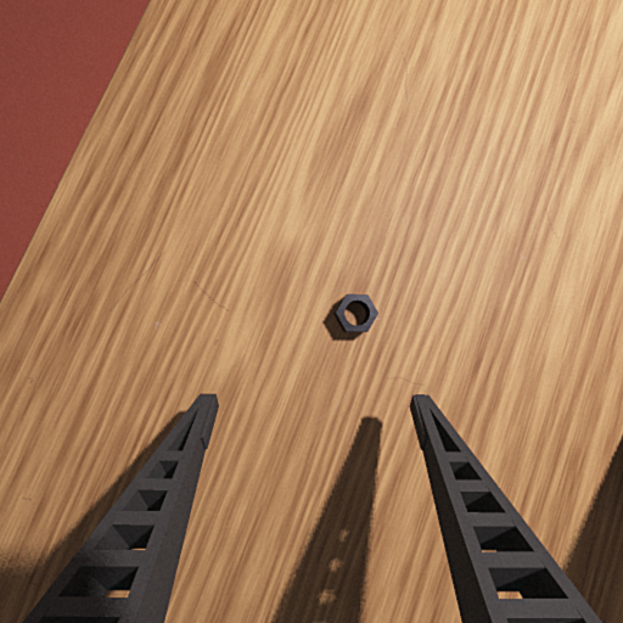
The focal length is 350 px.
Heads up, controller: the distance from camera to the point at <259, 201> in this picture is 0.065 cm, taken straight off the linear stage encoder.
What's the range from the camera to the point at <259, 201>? It looks closer to 16 cm, so I'd double-check that 0.065 cm.
